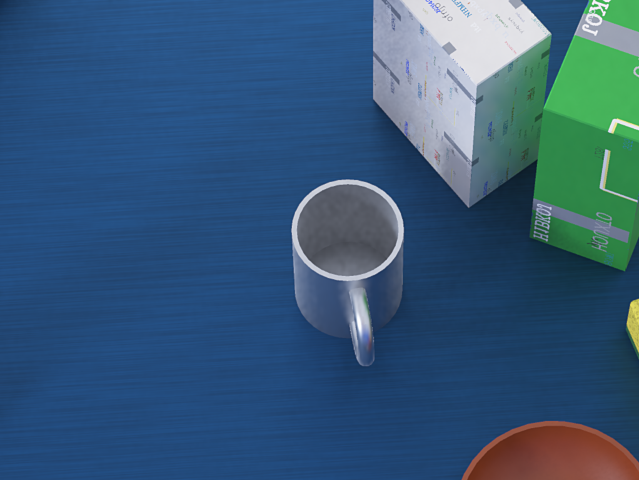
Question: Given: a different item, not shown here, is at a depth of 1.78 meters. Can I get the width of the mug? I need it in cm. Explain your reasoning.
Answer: Distance ≈ 187.7 cm
Endpoints: (294, 272), (402, 272)
Size in the image = 402 - 294 = 108 px
Focal length ≈ 3110 px
True size = distance · size in the image / focal length = 187.7 · 108 / 3110 = 6.5 cm
